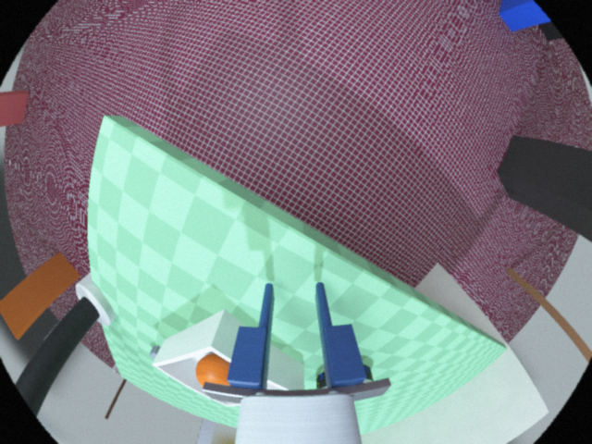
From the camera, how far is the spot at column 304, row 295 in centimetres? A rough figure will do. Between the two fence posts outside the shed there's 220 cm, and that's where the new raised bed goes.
Roughly 18 cm.

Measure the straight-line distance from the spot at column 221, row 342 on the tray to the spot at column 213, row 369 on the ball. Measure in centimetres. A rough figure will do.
Roughly 7 cm.

